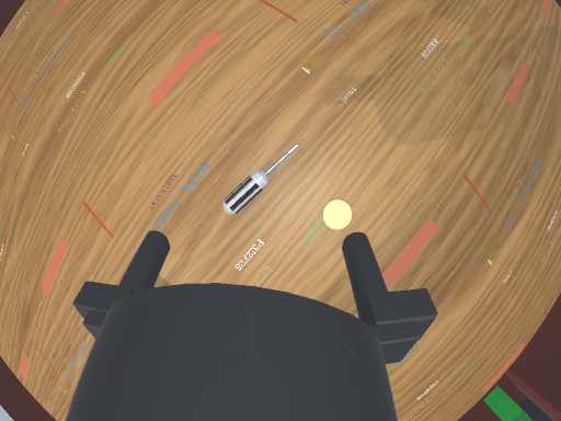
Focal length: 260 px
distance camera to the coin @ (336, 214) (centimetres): 22
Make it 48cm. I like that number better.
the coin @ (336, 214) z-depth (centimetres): 22
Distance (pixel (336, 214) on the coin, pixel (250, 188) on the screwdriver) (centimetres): 8
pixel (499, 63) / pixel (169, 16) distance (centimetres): 39
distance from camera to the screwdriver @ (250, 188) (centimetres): 21
